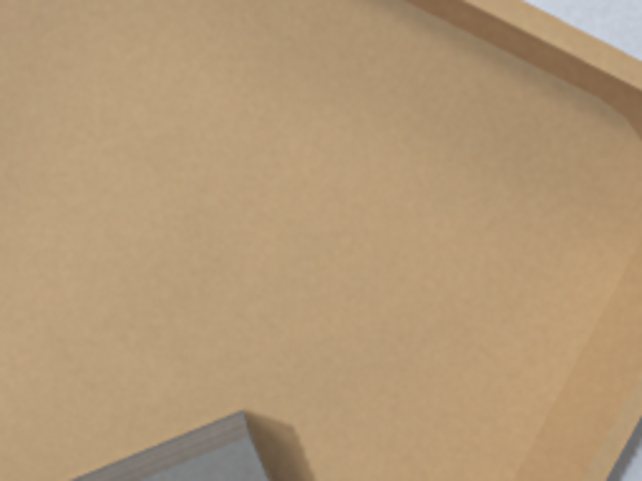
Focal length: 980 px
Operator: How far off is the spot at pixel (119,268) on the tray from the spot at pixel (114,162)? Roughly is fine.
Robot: 2 cm
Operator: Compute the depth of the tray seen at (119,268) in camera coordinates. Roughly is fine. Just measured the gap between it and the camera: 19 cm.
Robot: 19 cm
